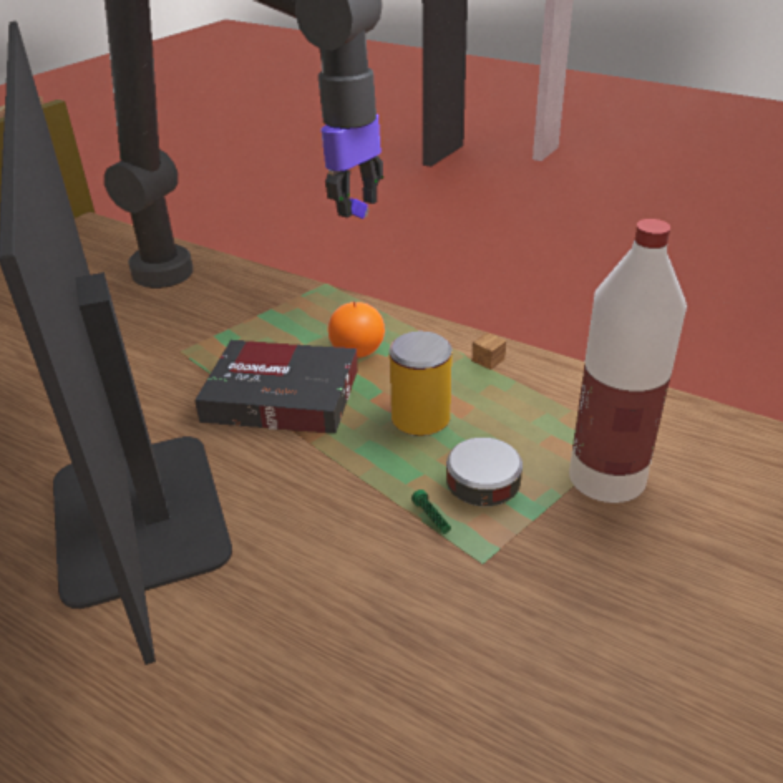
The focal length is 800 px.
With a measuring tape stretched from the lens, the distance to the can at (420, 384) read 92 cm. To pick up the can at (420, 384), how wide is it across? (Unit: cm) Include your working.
Depth = 92.0 cm (your figure)
Endpoints: (390, 384), (450, 384)
Size in the image = 450 - 390 = 60 px
Real size = depth × size in the image / focal length = 92.0 × 60 / 800 = 6.9 cm
